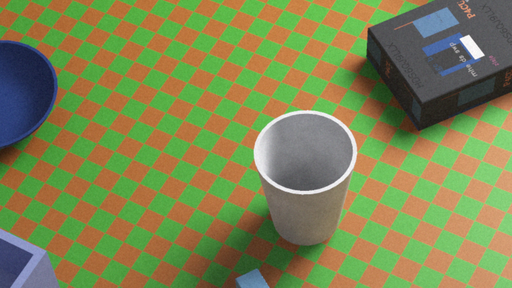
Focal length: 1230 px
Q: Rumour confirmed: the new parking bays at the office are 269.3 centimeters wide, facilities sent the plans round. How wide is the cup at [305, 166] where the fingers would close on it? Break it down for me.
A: Distance ≈ 95.0 cm
Edge pixels: (255, 163), (347, 189)
Size in pixels = sqrt((347 - 255)^2 + (189 - 163)^2) = 96 px
Physical size = distance * size in pixels / focal length = 95.0 * 96 / 1230 = 7.4 cm
